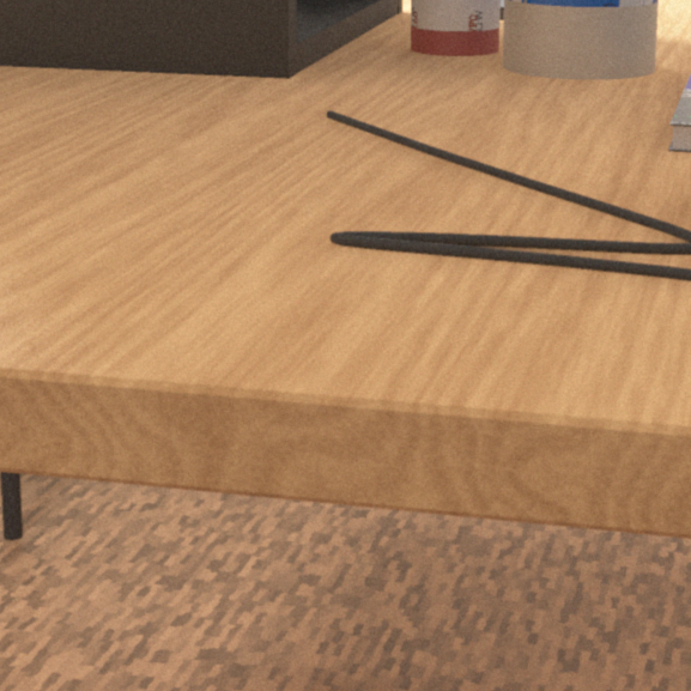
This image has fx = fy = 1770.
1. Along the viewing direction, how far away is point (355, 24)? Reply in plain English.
The depth of point (355, 24) is 1117 mm.
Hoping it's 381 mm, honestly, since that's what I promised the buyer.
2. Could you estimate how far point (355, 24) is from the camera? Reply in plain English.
Point (355, 24) sits 1117 mm from the camera.
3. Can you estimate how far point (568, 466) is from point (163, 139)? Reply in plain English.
The distance from point (163, 139) to point (568, 466) is 392 mm.
